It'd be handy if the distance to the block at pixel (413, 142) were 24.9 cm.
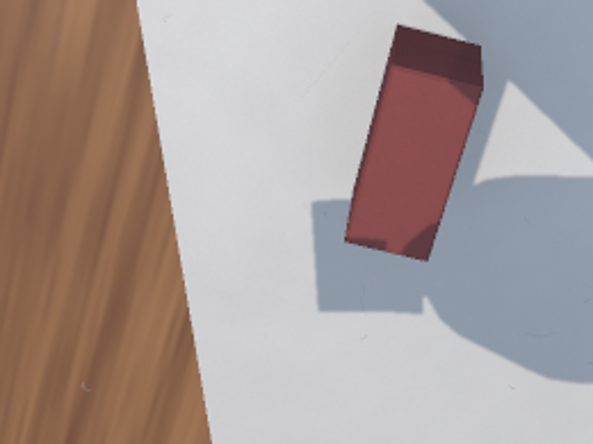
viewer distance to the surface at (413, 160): 22.2 cm
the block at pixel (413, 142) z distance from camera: 22 cm
